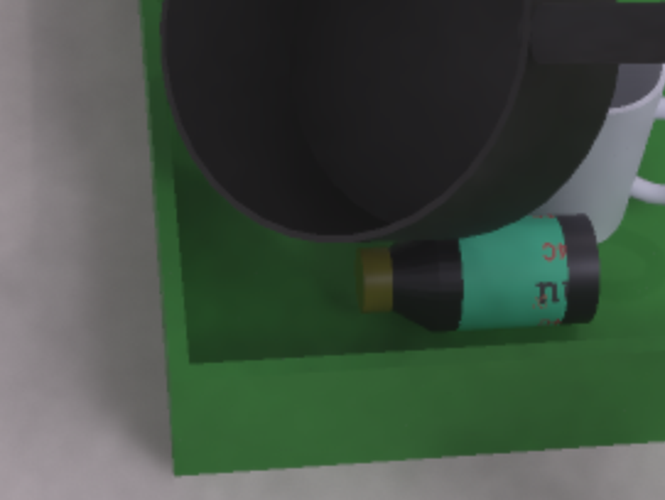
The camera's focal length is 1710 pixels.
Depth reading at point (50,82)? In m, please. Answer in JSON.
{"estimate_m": 0.879}
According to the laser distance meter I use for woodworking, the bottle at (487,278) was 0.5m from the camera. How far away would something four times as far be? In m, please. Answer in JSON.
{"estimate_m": 2}
